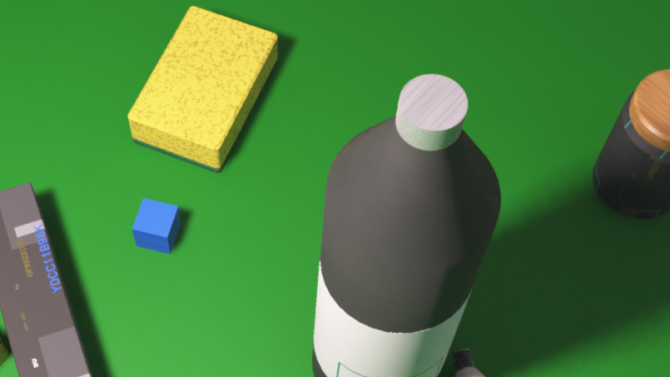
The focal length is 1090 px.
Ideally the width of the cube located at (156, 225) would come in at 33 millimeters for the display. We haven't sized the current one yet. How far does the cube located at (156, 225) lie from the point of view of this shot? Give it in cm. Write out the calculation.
Actual size ~ 3.1 cm
Edges: (135, 220), (177, 231)
Apparent size = sqrt((177 - 135)**2 + (231 - 220)**2) = 43 px
Distance from the camera = focal length * actual size / apparent size = 1090 * 3.1 / 43 = 78.6 cm
